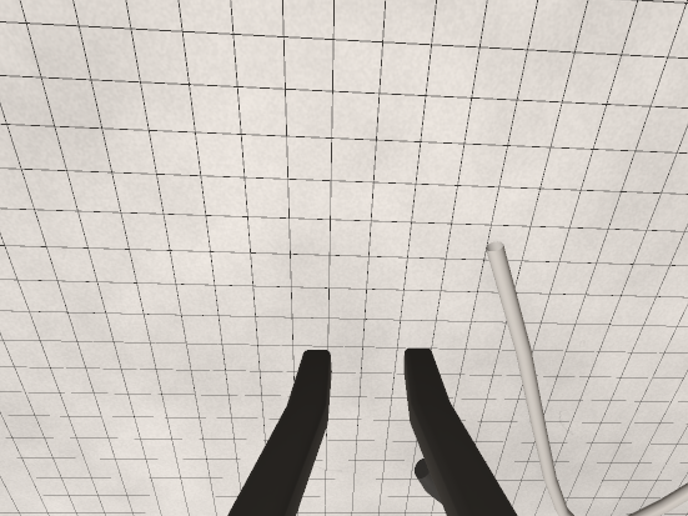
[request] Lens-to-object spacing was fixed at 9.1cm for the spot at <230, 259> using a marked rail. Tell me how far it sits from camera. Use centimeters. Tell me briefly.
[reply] It's 9.1cm, as stated.
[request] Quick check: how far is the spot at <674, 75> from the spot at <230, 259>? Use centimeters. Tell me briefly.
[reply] I get 8.7cm.
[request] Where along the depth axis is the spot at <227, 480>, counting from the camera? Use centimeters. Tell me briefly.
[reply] 12.6cm.
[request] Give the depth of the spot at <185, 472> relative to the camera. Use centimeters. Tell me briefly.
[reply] It's 12.4cm away.
